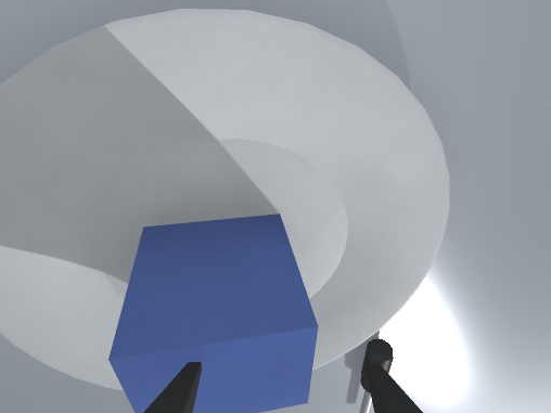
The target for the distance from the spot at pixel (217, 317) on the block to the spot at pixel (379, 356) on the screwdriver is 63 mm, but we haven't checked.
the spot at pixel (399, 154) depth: 169 mm
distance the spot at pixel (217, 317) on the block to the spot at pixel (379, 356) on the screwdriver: 208 mm
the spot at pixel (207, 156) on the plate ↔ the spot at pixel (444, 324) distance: 282 mm
